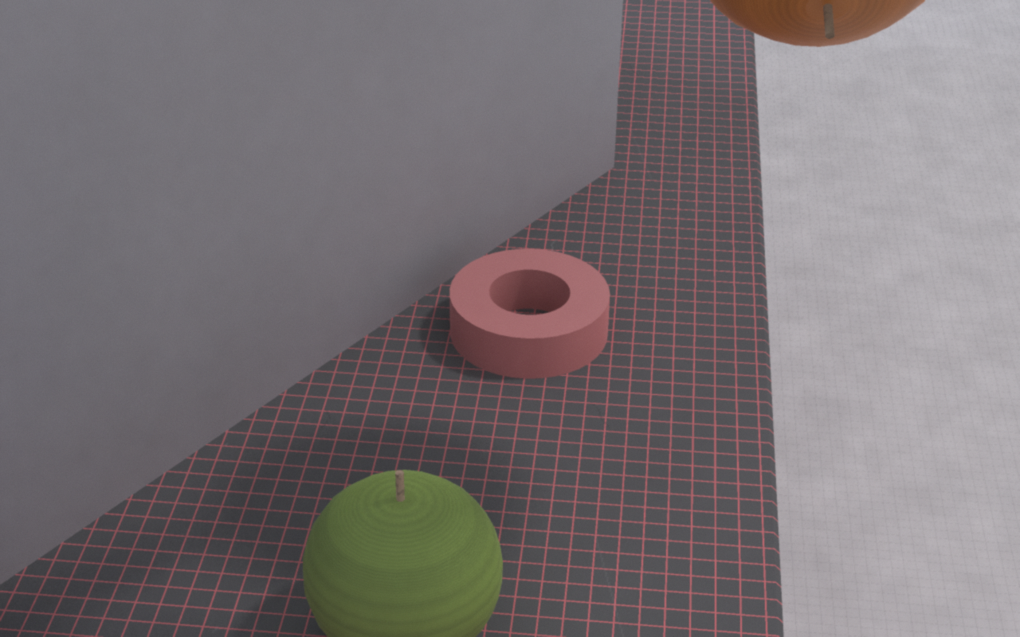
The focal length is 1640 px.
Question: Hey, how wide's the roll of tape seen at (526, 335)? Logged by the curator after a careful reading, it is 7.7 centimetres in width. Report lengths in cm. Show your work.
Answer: True size ≈ 7.7 cm (from the question)
There's nothing to calculate: the width is 7.7 cm.
